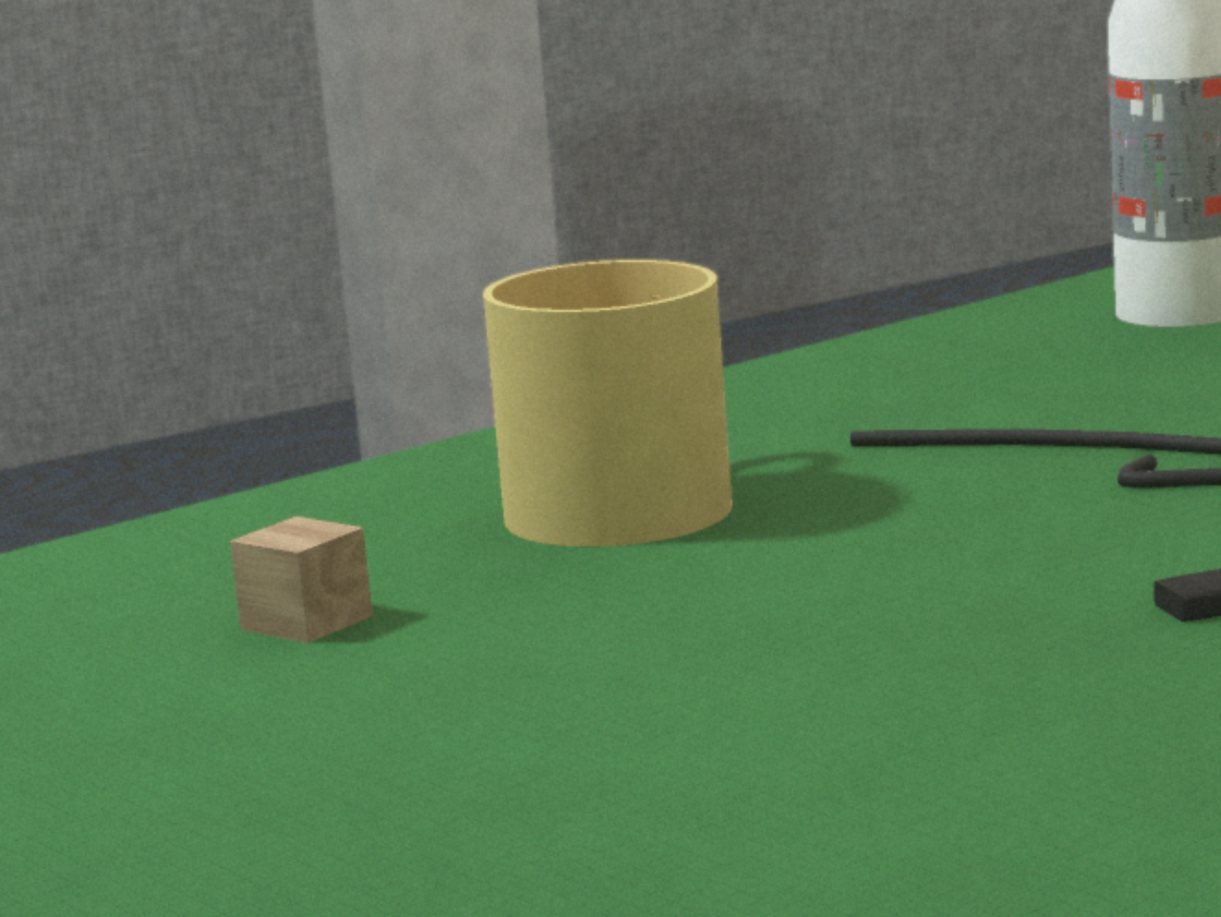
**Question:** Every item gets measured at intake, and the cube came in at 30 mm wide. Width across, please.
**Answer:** 30 mm

